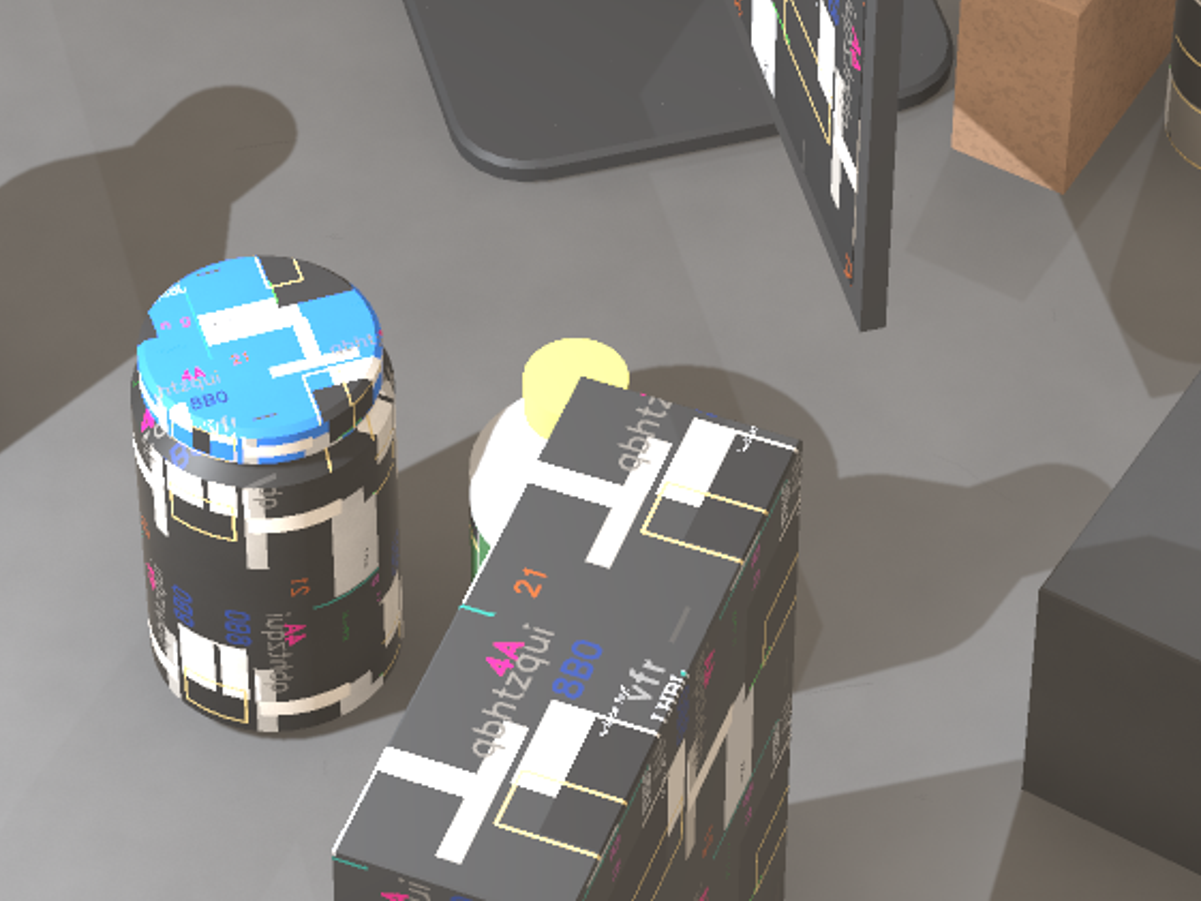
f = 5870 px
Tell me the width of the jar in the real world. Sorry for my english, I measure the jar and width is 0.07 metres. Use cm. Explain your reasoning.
True size = 7.0 cm (given)
No estimate is needed, so the answer is 7.0 cm.
